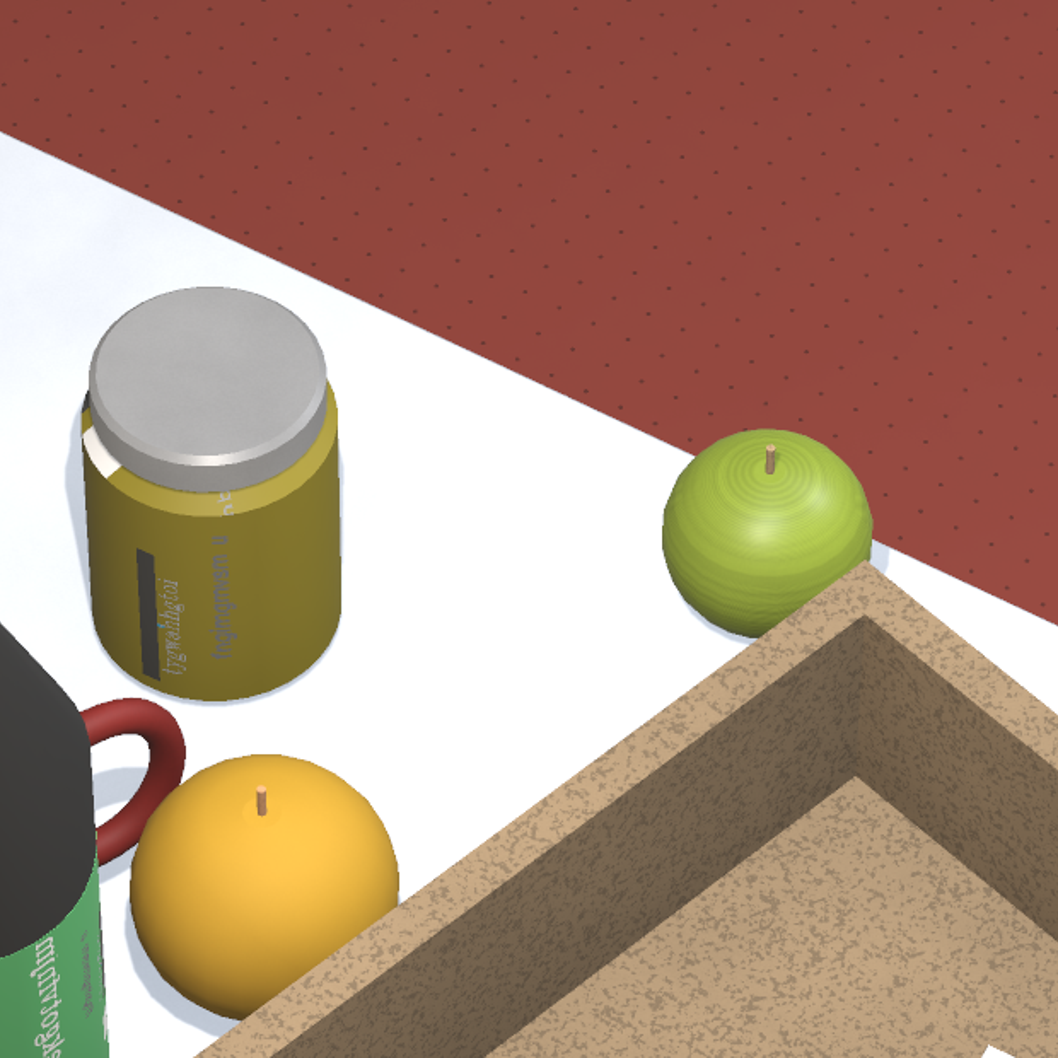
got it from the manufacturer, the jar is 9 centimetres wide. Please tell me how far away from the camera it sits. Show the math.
Real size = 9.0 cm (from the question)
Endpoints: (86, 498), (339, 489)
Apparent size = √((339 - 86)² + (498 - 489)²) = 253 px
Focal length ≈ 8050 px
Distance = focal length · real size / apparent size = 8050 · 9.0 / 253 = 286.4 cm
